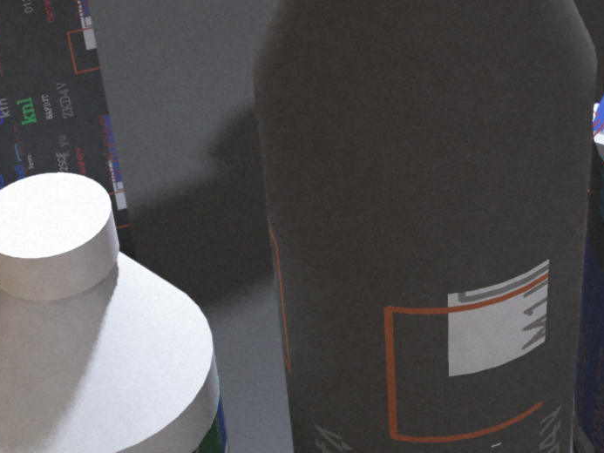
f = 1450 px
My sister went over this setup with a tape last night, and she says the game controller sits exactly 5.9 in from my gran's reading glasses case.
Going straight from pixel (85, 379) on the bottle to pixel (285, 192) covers 2.6 in.
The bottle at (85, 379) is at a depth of 13.3 in.
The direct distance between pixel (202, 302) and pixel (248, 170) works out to 3.1 in.
